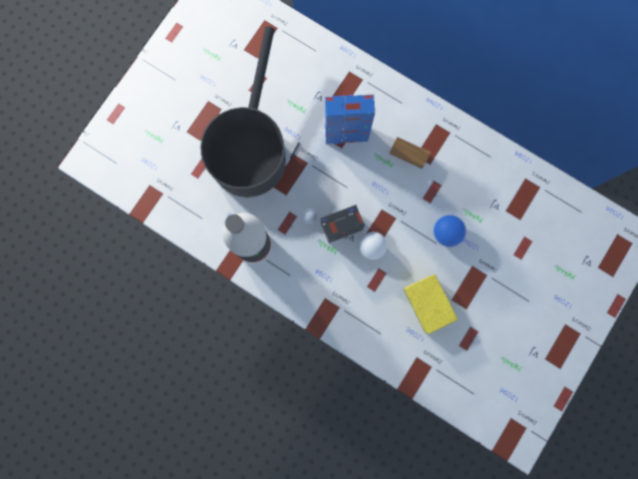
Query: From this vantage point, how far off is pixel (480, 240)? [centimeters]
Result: About 124.1 cm.
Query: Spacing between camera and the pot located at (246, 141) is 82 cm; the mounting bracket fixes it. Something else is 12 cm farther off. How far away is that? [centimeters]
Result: That comes to 94 cm.
